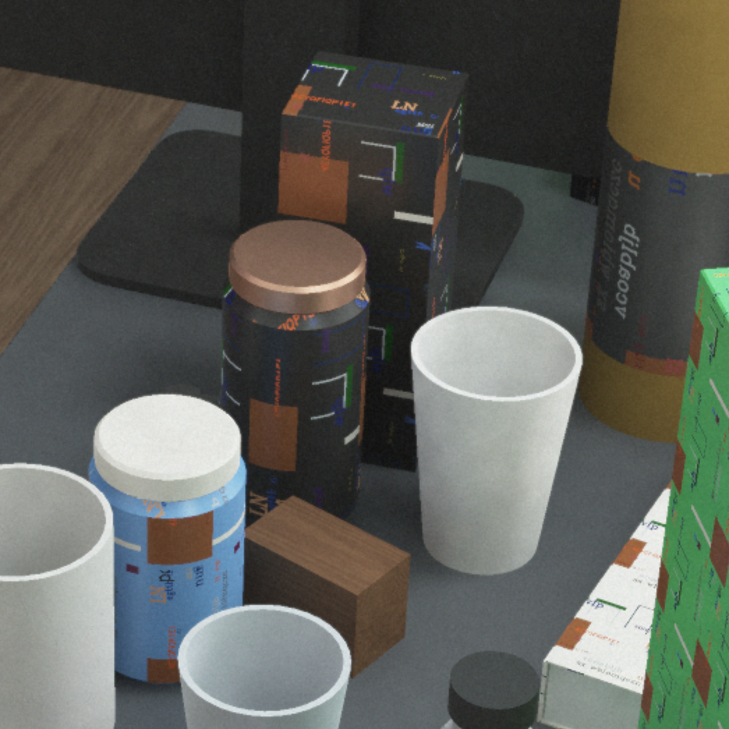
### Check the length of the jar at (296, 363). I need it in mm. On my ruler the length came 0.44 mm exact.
0.44 mm can't be right. It looks like about 128 mm.

